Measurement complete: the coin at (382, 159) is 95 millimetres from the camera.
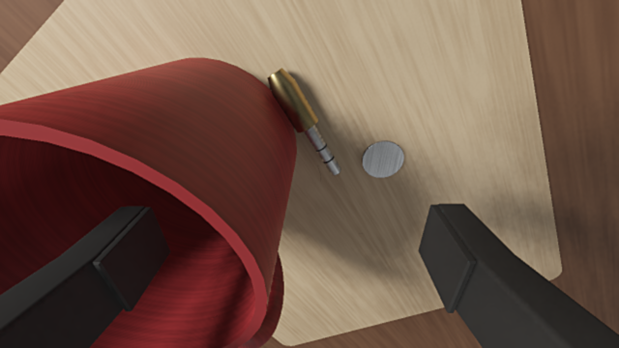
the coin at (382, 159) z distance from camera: 95 millimetres
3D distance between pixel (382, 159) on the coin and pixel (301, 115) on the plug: 36 millimetres
